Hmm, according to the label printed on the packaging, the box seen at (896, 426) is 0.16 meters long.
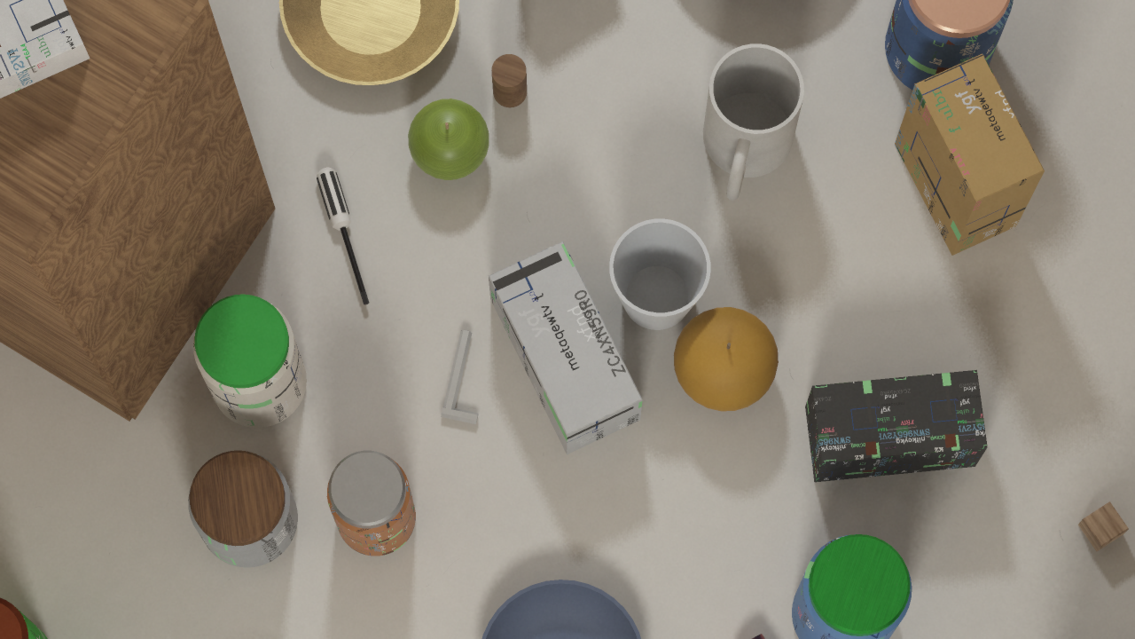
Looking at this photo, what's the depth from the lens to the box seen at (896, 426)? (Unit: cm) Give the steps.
True size = 16.0 cm, as given
Opposite edges: (808, 434), (982, 417)
Size in pixels = sqrt((982 - 808)^2 + (434 - 417)^2) = 175 px
Focal length: about 3080 px
Depth = focal length * true size / size in pixels = 3080 * 16.0 / 175 = 281.6 cm
